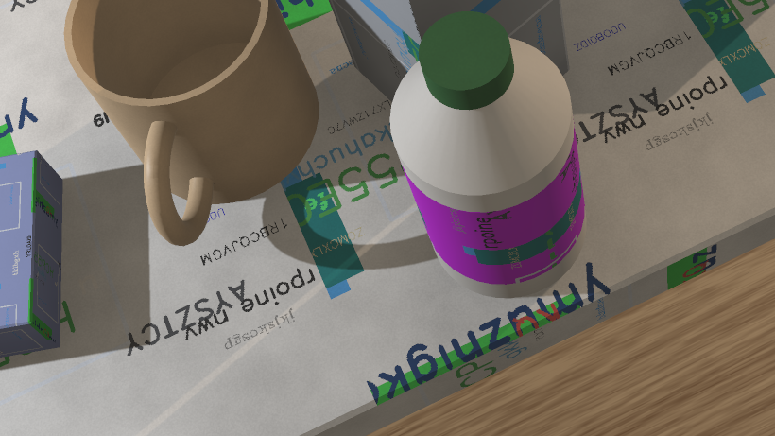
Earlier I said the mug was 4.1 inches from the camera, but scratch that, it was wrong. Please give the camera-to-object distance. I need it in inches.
24
